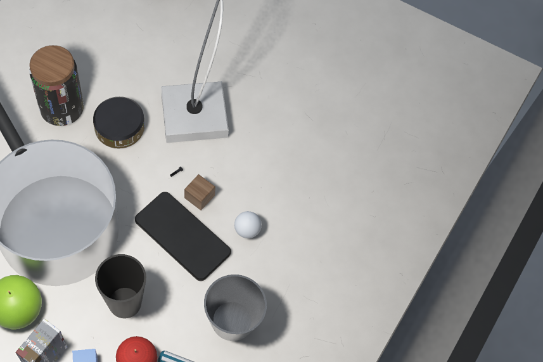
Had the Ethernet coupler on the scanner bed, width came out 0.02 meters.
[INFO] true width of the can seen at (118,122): 0.08 meters
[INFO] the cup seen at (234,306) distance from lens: 1.33 meters
